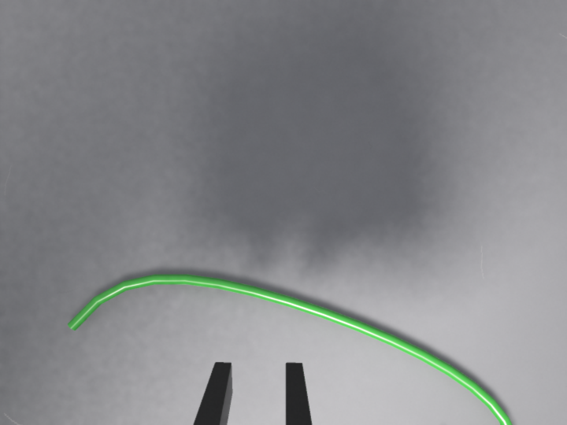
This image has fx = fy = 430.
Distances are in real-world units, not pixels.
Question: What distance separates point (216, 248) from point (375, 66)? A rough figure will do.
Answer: 0.15 m

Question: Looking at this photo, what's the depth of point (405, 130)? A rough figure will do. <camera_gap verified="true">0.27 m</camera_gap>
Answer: 0.27 m

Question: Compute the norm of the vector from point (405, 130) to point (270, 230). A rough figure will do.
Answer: 0.11 m

